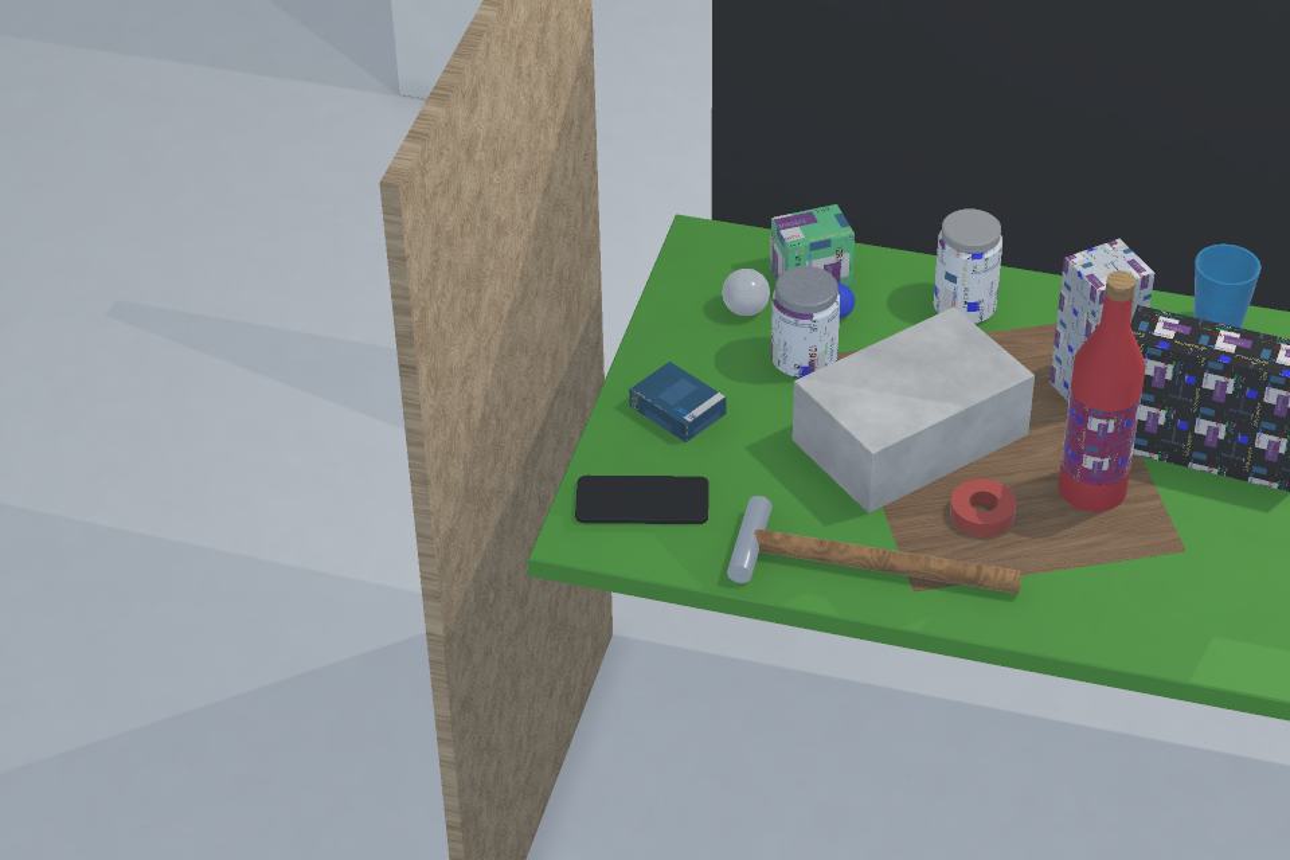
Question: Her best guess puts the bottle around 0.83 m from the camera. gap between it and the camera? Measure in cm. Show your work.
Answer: Physical size ≈ 7.2 cm
Edges: (1071, 386), (1139, 396)
Size in the image = √((1139 − 1071)² + (396 − 386)²) = 69 px
Focal length ≈ 2660 px
Depth = focal length × physical size / size in the image = 2660 × 7.2 / 69 = 277.6 cm
